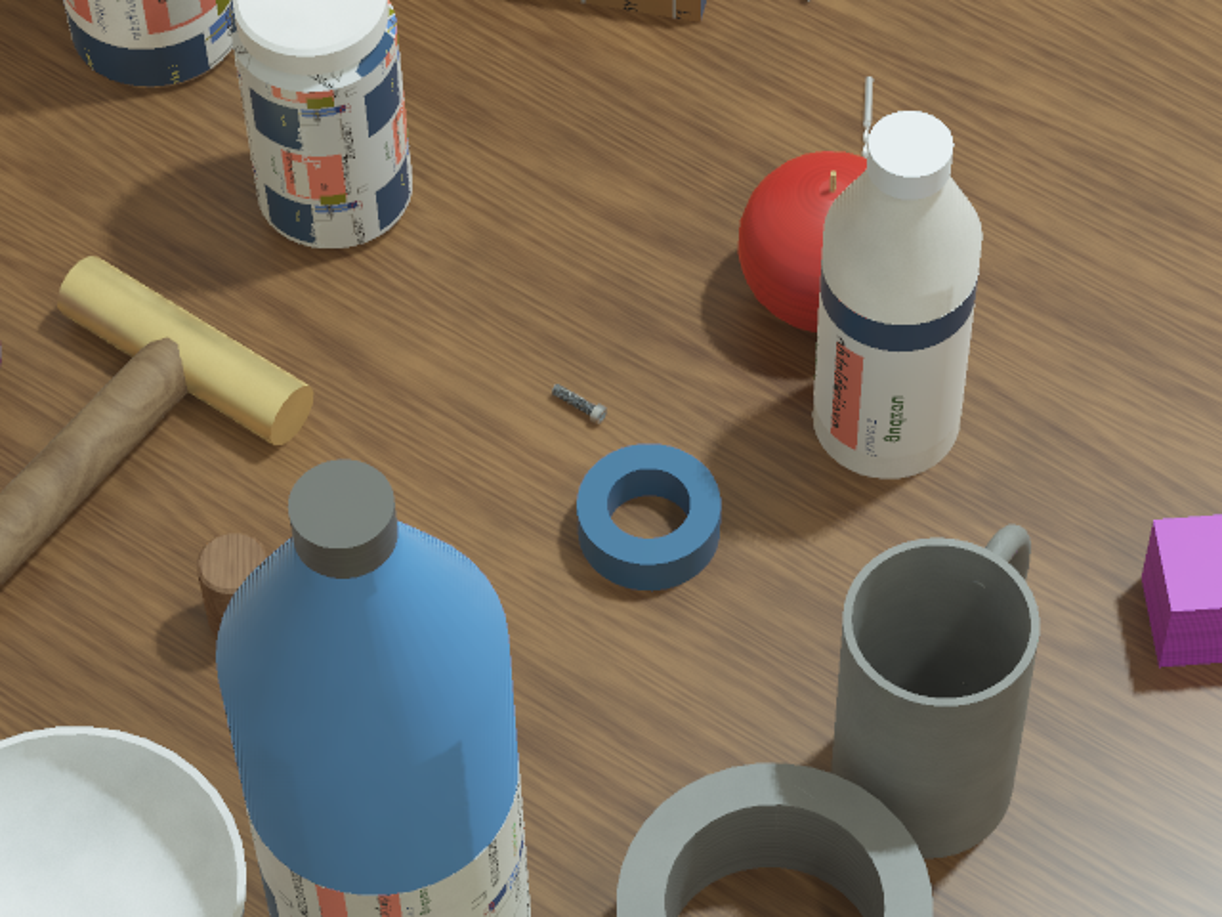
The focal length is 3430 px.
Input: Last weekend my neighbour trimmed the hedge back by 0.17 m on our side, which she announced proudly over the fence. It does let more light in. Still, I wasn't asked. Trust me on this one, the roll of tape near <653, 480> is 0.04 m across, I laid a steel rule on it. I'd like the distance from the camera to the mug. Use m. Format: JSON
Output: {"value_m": 0.93}
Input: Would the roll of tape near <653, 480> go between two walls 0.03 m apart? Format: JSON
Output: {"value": false}
